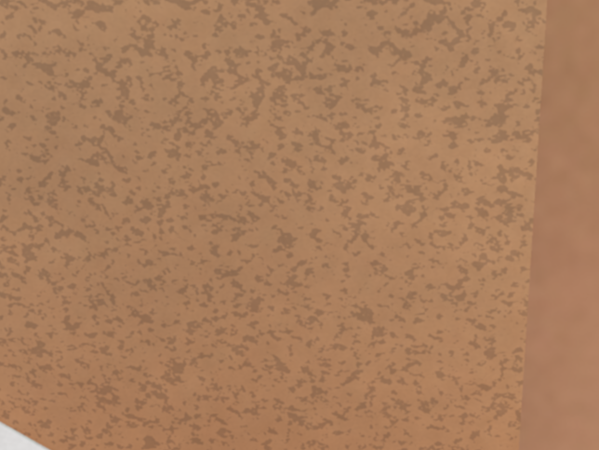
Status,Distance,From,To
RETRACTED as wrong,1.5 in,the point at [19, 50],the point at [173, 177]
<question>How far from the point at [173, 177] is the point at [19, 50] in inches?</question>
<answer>roughly 1.6 in</answer>
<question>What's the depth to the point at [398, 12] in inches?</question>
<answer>roughly 16.4 in</answer>
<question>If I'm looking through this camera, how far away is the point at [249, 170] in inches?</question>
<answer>roughly 17.6 in</answer>
